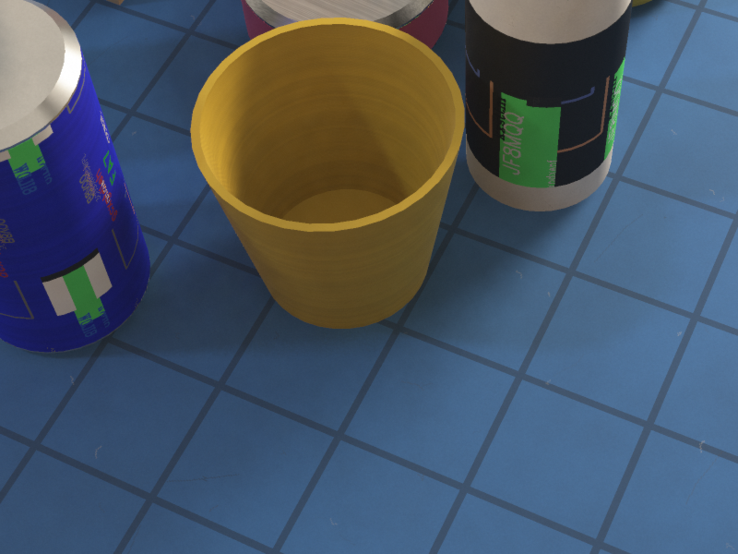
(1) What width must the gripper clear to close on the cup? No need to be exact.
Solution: It's about 9 centimetres across.
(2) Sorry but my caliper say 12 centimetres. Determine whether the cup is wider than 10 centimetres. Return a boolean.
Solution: true
